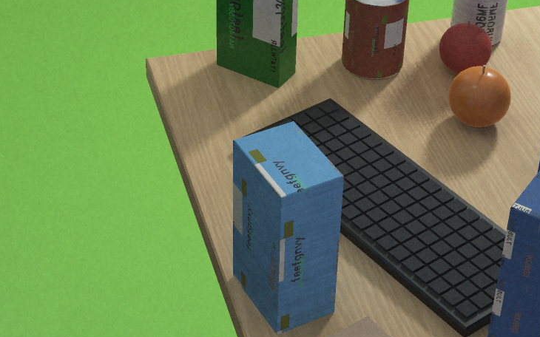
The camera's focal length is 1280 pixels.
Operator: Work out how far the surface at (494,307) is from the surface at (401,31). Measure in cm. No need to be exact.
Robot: 48 centimetres.
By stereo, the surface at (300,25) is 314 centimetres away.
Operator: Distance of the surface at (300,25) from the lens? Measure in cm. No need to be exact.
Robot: 314 centimetres.
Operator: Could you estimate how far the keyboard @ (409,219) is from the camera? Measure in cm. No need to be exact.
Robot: 130 centimetres.
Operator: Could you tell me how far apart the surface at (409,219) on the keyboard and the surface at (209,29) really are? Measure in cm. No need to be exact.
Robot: 188 centimetres.
